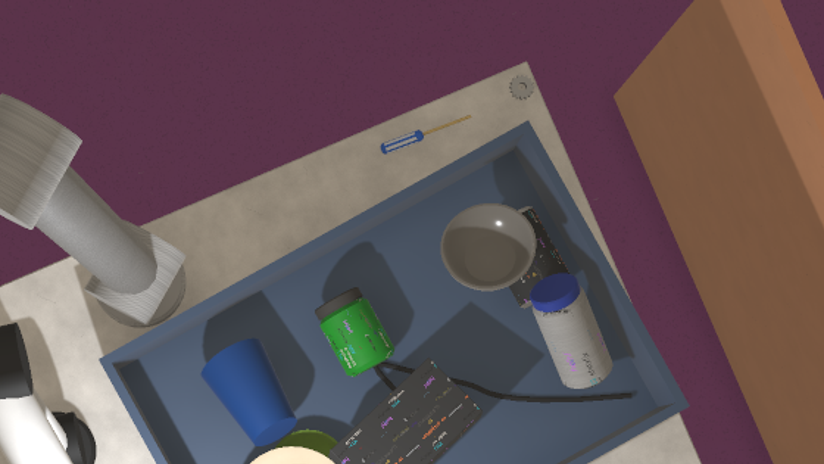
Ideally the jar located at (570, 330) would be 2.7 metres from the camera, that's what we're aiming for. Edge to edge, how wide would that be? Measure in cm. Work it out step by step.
Distance ≈ 246.2 cm
Endpoints: (546, 341), (595, 321)
Span in pixels = sqrt((595 - 546)^2 + (341 - 321)^2) = 53 px
Focal length ≈ 2010 px
Actual span = distance * span in pixels / focal length = 246.2 * 53 / 2010 = 6.5 cm
